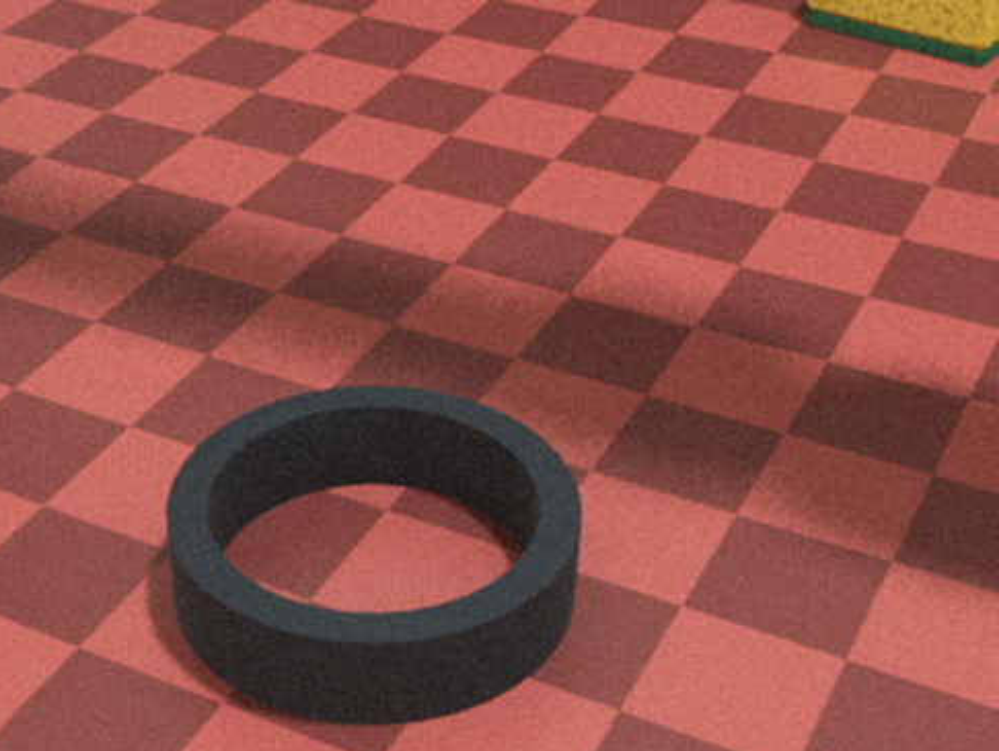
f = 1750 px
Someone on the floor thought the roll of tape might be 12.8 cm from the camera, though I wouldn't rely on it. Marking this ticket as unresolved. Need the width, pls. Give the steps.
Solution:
Distance from the camera ≈ 38.6 cm
Endpoints: (169, 555), (578, 555)
Span in pixels = 578 - 169 = 409 px
Real span = distance from the camera · span in pixels / focal length = 38.6 · 409 / 1750 = 9.0 cm
